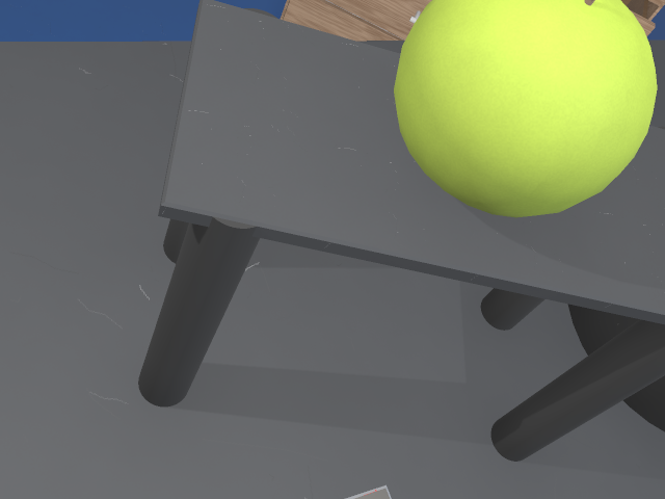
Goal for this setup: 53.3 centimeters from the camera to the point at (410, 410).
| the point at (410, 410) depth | 41.2 centimeters. |
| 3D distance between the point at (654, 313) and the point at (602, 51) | 10.7 centimeters. |
